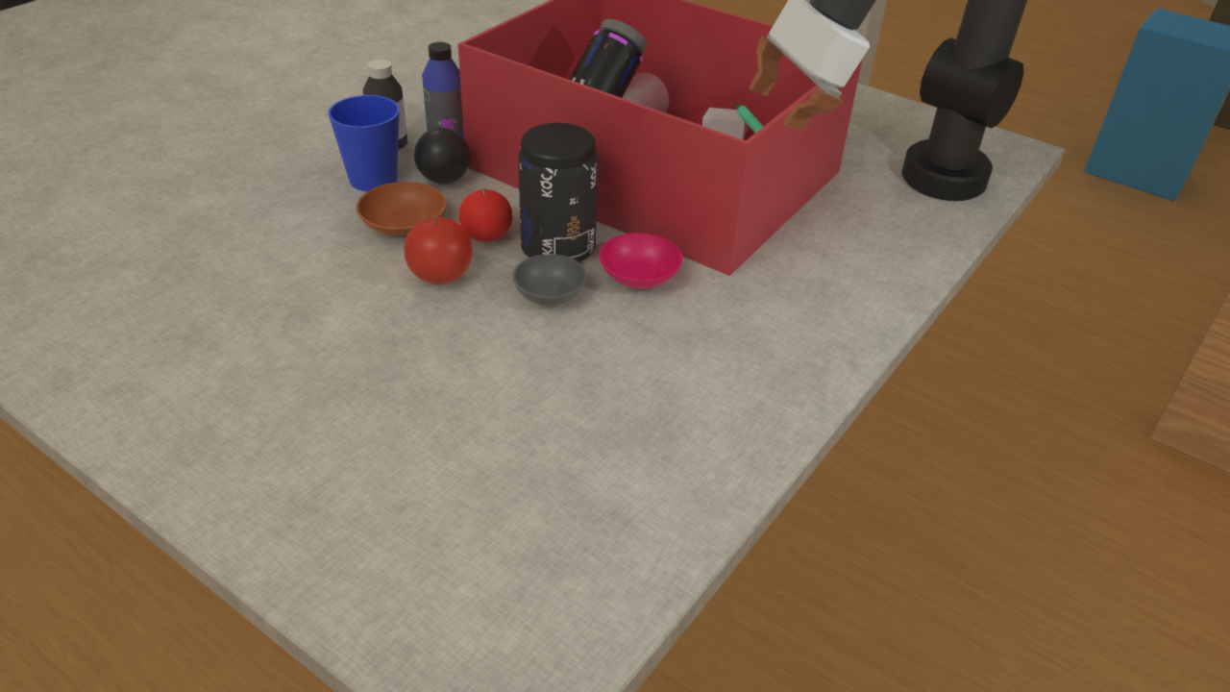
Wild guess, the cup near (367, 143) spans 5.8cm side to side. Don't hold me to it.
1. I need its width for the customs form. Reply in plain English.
That'd be about 7.5cm.
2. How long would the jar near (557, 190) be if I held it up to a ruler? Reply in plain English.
That's around 14.4cm.
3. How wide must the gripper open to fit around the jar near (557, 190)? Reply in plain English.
Close to 8.5cm.
